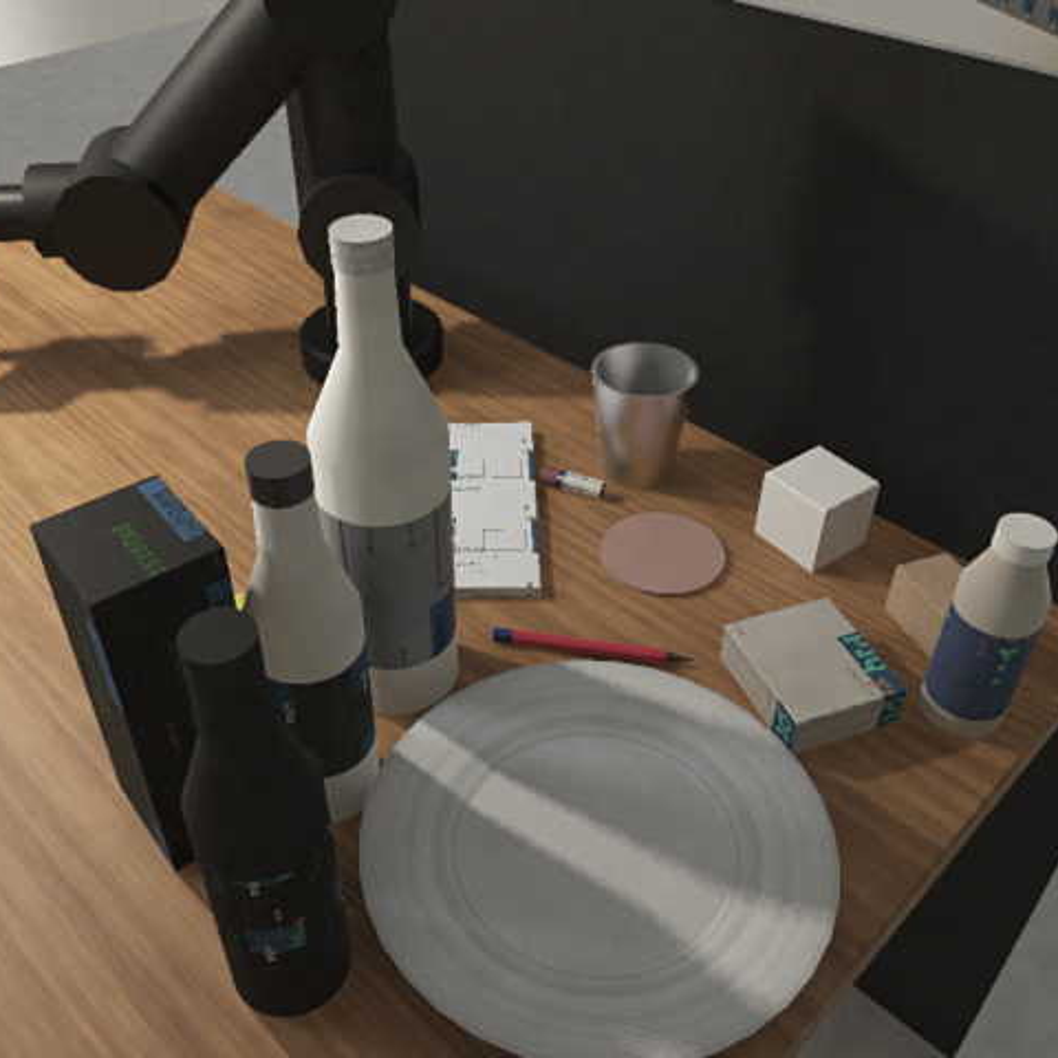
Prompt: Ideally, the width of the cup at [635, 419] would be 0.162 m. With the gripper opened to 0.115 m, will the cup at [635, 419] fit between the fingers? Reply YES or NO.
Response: YES

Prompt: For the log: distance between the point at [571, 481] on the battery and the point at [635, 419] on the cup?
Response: Around 0.073 m

